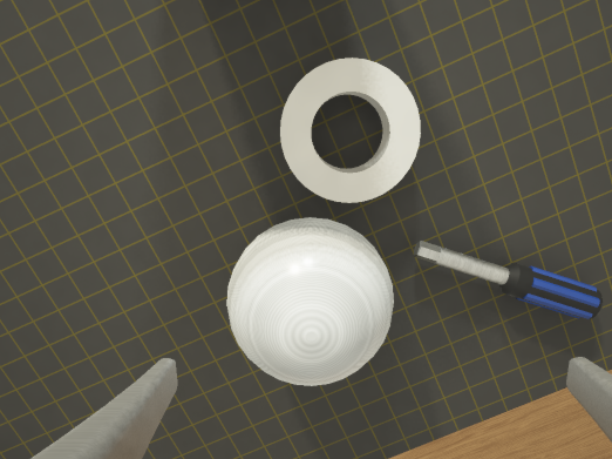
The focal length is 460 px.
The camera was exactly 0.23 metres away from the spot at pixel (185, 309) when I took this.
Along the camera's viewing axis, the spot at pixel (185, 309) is 0.23 metres out.
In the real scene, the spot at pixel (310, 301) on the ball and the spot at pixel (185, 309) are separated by 0.096 metres, point to point.
